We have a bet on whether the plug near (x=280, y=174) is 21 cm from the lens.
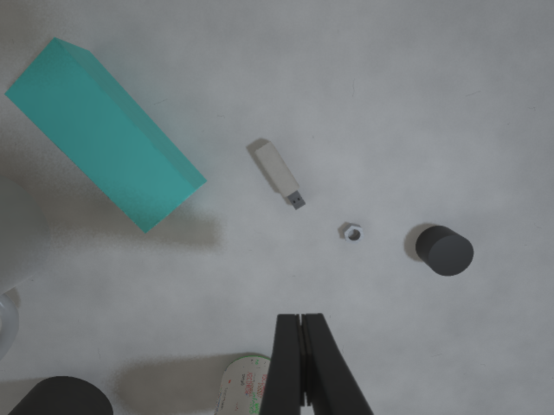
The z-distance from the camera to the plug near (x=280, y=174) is 19 cm.
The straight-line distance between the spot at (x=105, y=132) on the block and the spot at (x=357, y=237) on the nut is 17 cm.
